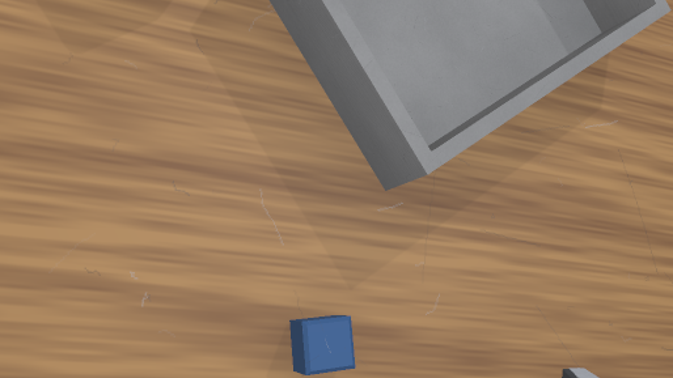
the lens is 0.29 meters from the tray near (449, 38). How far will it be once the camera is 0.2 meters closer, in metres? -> Going by the figure you gave, it's 0.09 meters.
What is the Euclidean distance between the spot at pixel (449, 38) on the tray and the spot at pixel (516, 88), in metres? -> It comes to 0.04 meters.
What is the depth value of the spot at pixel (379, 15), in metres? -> 0.28 meters.
